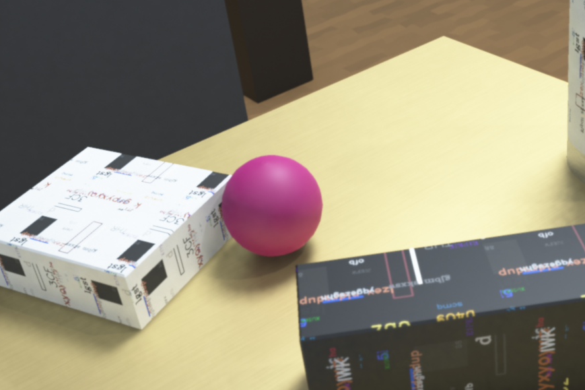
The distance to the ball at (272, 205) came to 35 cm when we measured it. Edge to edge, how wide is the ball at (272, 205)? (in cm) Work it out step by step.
Distance from the camera = 35.0 cm (as stated)
Edge pixels: (236, 241), (307, 170)
Size in pixels = √((307 - 236)² + (241 - 170)²) = 100 px
Focal length ≈ 860 px
True size = distance from the camera · size in pixels / focal length = 35.0 · 100 / 860 = 4.1 cm
